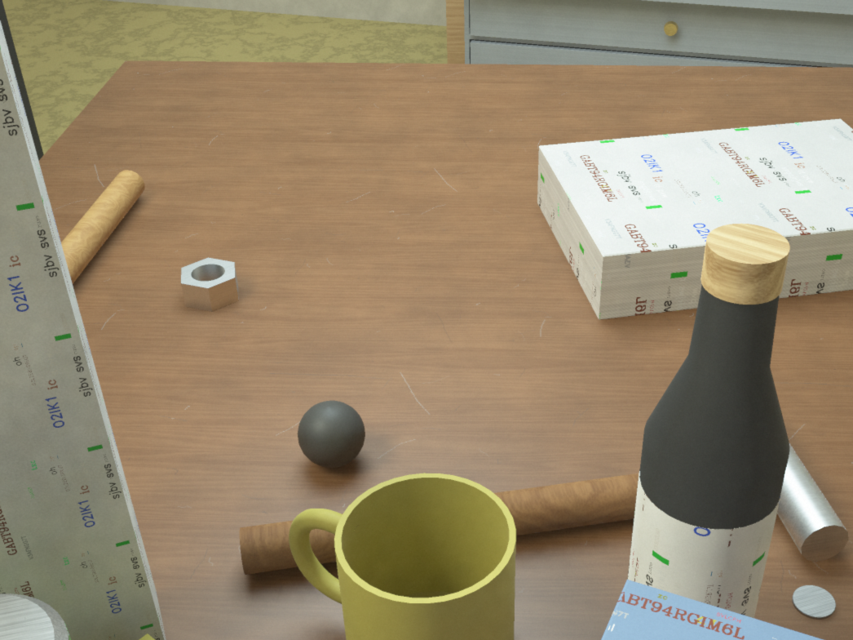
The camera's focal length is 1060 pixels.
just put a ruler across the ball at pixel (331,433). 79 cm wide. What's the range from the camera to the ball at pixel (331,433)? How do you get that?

79 cm can't be right, so I'll go by the picture.
Actual size ≈ 3.9 cm
Opposite edges: (298, 434), (364, 434)
Apparent size = 364 - 298 = 66 px
Distance from the camera = focal length · actual size / apparent size = 1060 · 3.9 / 66 = 62.6 cm
